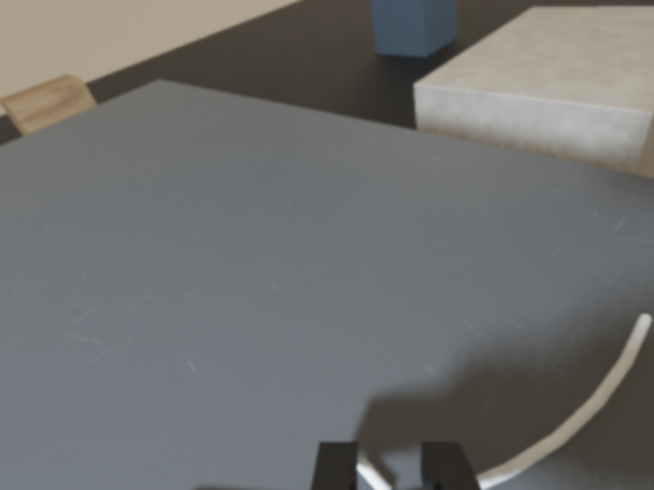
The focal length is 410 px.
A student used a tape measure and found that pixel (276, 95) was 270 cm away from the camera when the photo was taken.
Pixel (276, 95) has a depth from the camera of 270 cm.
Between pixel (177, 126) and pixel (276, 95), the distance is 239.8 cm.
